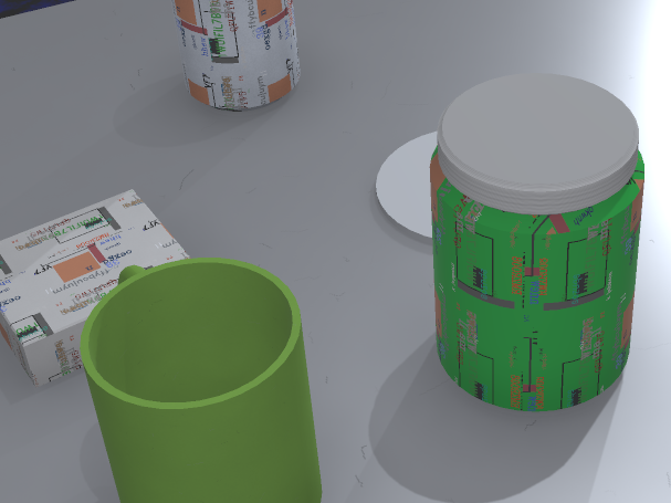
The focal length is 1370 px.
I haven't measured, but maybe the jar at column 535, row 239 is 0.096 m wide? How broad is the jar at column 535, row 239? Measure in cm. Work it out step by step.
Depth ≈ 55.6 cm
Endpoints: (432, 242), (638, 242)
Size in the image = 638 − 432 = 206 px
Physical size = depth × size in the image ÷ focal length = 55.6 × 206 ÷ 1370 = 8.4 cm
